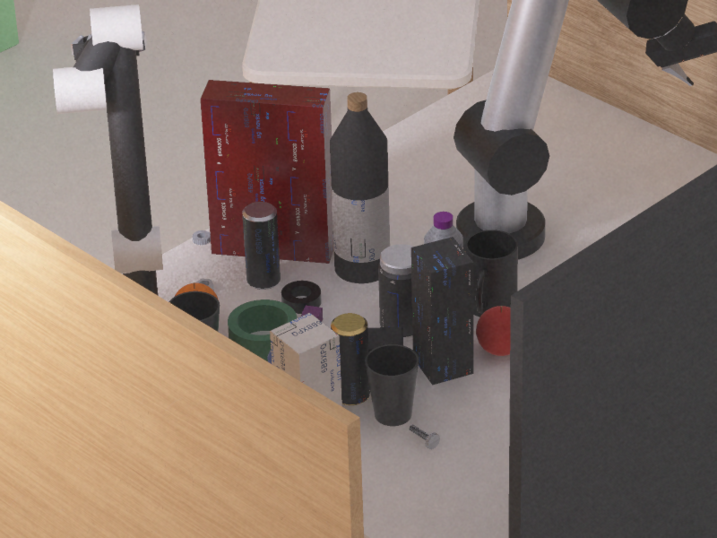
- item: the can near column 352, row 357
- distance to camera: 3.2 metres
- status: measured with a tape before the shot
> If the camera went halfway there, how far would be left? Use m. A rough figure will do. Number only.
1.6
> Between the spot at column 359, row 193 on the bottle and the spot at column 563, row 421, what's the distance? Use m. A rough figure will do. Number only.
0.7
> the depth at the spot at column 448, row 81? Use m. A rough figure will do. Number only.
4.2
